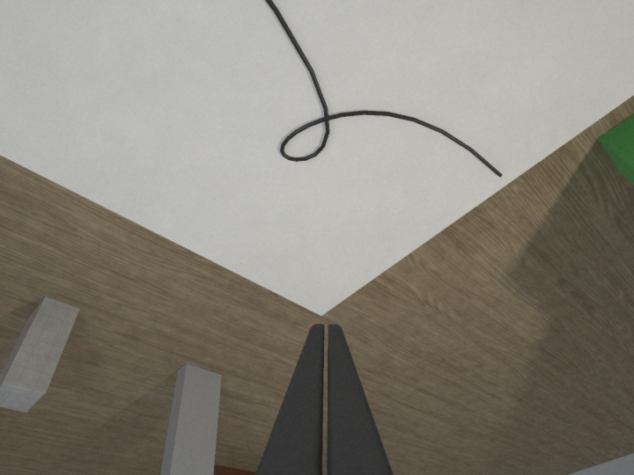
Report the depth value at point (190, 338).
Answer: 164.4 centimeters
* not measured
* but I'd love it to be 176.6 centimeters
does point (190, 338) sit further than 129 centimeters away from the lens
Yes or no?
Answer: yes
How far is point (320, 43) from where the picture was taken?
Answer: 26 centimeters
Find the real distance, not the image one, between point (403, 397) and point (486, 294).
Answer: 86.3 centimeters
